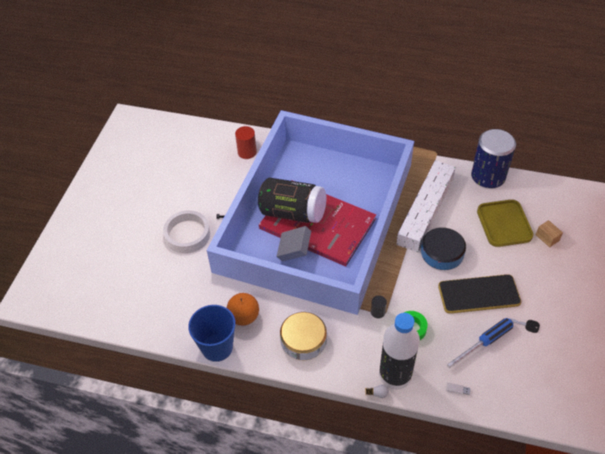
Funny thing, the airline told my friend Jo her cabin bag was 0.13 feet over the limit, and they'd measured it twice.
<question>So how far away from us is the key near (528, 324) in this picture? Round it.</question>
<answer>4 feet</answer>
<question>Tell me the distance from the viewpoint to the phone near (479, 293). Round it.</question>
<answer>5 feet</answer>
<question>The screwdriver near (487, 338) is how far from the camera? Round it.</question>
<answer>4 feet</answer>
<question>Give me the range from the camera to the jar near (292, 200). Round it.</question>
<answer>5 feet</answer>
